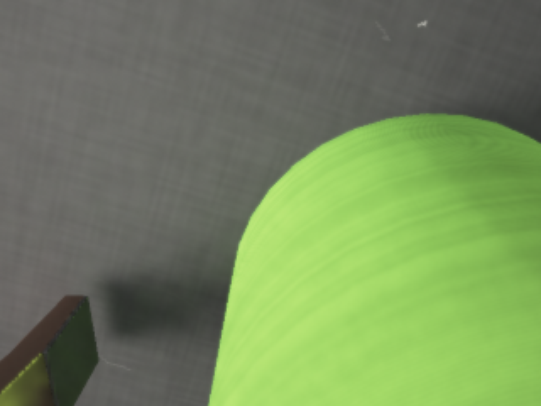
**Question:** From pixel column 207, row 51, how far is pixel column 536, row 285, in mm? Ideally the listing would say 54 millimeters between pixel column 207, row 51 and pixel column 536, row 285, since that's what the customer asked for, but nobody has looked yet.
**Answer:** Roughly 74 millimeters.

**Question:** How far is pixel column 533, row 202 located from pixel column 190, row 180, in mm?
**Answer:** Roughly 71 millimeters.

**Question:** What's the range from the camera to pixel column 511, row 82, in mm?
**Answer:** Roughly 94 millimeters.

